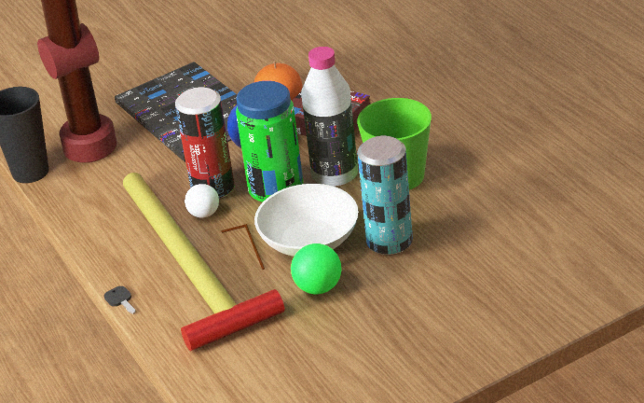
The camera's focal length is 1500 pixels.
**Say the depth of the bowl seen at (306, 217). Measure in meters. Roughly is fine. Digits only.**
1.8

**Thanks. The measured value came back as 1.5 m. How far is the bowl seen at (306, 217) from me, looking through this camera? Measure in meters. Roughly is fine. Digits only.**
1.5

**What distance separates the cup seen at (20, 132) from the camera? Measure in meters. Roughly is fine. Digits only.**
1.6

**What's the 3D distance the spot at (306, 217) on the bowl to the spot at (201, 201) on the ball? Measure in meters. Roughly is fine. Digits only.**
0.1

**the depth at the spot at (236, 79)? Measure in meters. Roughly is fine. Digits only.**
1.7

